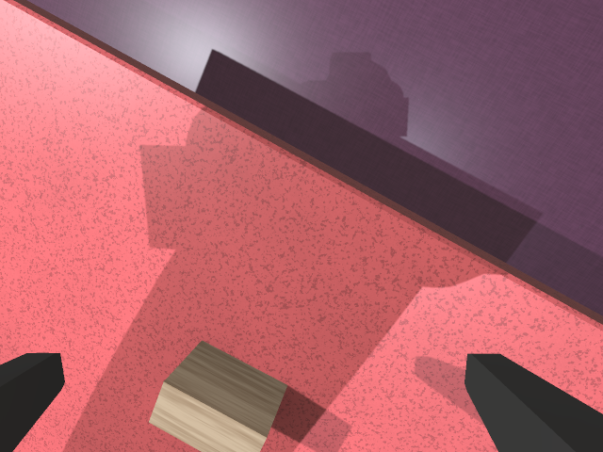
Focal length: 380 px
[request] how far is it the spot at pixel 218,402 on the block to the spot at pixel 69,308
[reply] 10.8 cm
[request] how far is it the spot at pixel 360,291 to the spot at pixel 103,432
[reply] 17.9 cm
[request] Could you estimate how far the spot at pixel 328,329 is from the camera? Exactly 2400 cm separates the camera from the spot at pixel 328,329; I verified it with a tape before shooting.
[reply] I think there's been a mix-up: it looks like 17.9 cm, not 2400 cm.
